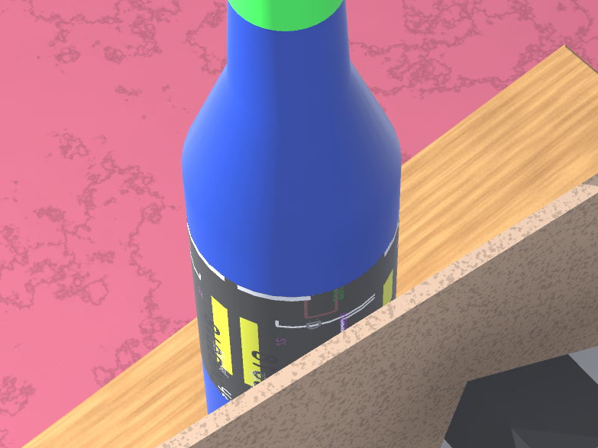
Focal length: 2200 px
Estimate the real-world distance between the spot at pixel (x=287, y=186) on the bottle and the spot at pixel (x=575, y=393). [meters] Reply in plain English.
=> 0.091 metres or so.
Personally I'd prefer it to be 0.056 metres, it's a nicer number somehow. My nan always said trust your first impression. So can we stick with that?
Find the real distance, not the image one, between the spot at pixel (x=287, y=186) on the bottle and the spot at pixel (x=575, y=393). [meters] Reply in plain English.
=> I get 0.091 metres.
